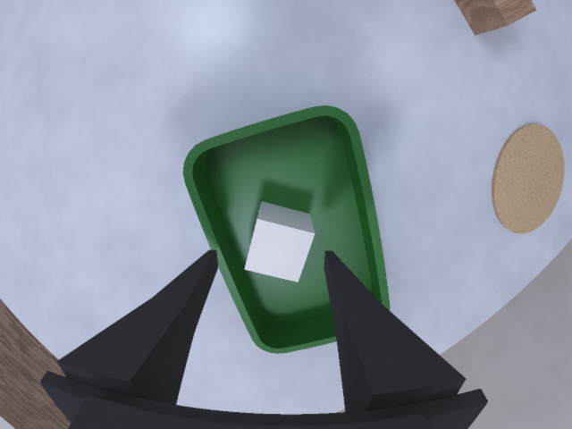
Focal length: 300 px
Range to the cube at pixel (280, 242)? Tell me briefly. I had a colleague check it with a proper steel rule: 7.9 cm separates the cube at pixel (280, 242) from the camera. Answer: That's 7.9 cm.
